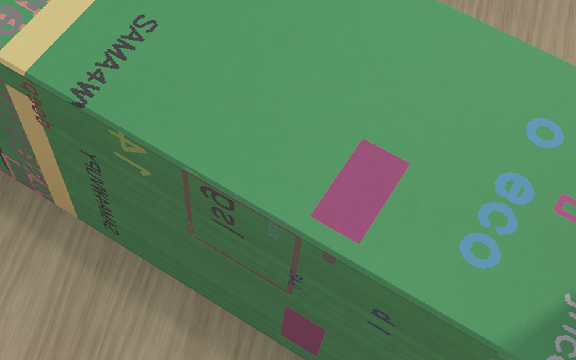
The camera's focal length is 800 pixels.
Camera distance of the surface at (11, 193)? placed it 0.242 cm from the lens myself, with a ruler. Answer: Roughly 0.242 m. The 0.242 cm figure must have the wrong number or unit.
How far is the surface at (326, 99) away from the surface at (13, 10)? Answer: about 0.076 m
